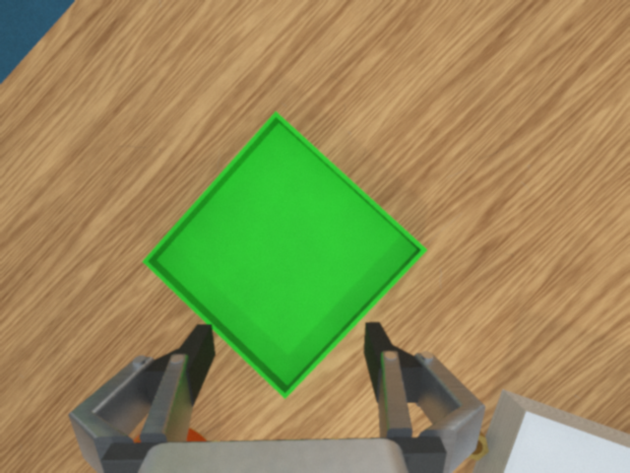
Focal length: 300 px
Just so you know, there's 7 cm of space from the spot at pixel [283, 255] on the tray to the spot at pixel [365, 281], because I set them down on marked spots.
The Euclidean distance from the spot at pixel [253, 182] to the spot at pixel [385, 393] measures 19 cm.
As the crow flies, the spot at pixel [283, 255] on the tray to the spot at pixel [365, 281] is 7 cm.
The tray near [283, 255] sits 24.8 cm from the camera.
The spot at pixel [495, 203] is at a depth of 24 cm.
